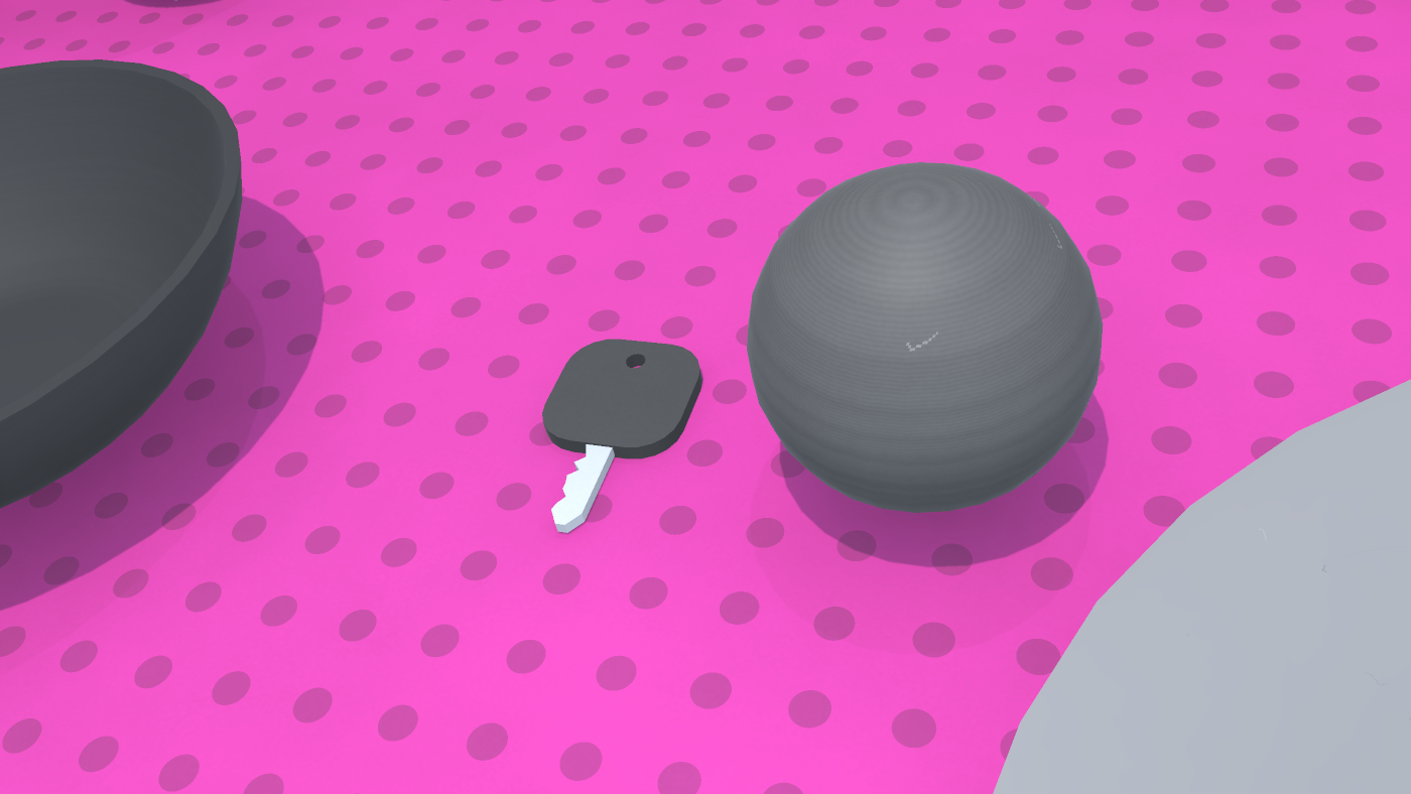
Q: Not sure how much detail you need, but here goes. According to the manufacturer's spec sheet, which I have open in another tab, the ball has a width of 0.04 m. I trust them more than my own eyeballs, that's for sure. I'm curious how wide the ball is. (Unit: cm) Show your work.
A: Real size = 4.0 cm (given)
No estimate is needed, so the answer is 4.0 cm.
